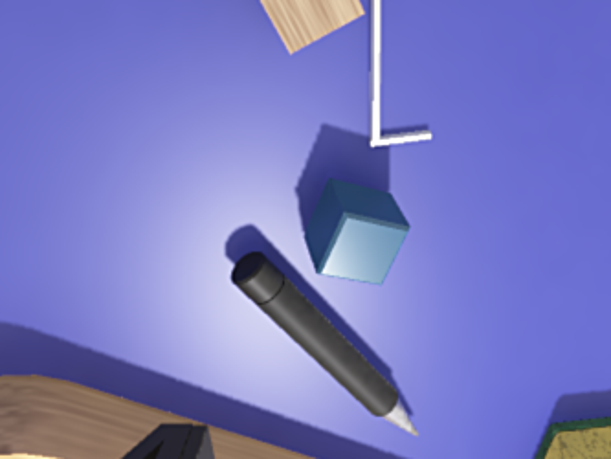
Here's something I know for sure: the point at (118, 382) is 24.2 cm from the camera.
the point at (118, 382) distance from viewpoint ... 24.2 cm
